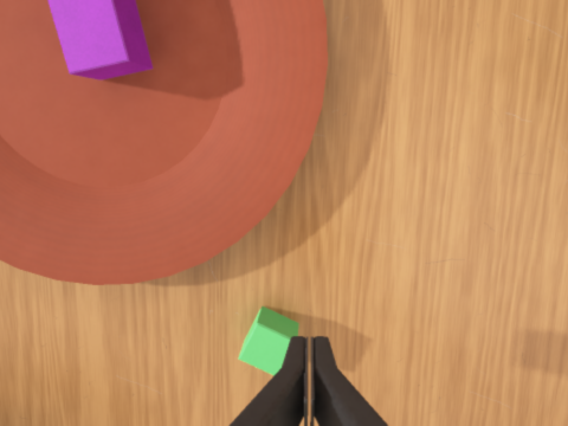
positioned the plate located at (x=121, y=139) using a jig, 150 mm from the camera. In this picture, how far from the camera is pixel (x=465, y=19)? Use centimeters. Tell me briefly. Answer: The camera is 13.7 cm from pixel (x=465, y=19).
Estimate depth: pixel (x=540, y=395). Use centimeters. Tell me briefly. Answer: 16 cm.
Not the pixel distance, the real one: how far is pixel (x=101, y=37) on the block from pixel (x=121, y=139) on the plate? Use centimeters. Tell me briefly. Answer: I get 3.4 cm.
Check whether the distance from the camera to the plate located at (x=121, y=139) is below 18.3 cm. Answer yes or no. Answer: yes
